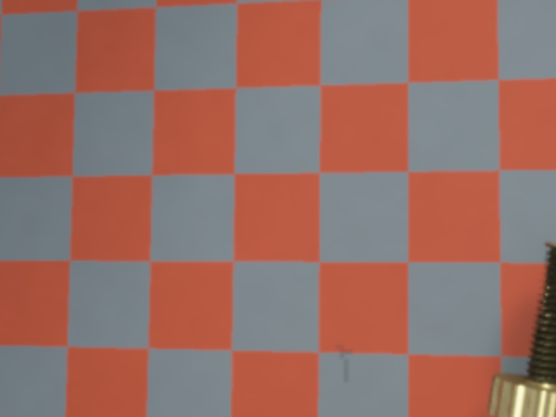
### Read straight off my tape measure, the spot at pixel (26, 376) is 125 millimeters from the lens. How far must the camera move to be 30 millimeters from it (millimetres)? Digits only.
95

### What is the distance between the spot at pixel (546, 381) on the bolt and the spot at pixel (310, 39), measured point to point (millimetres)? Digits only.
52

